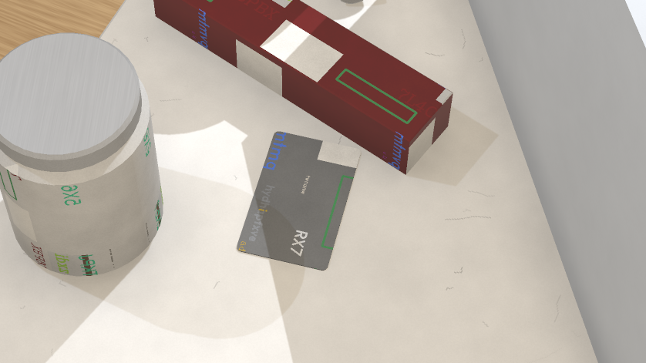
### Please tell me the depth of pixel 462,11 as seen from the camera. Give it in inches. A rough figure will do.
Maybe 37 inches.

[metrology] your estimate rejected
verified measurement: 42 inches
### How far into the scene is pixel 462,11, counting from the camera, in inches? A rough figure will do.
42 inches, going by the figure you gave.

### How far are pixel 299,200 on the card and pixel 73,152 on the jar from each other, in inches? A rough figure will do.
I get 8 inches.

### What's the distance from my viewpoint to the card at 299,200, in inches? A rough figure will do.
39 inches.

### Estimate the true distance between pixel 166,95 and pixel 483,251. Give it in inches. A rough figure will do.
I get 10 inches.

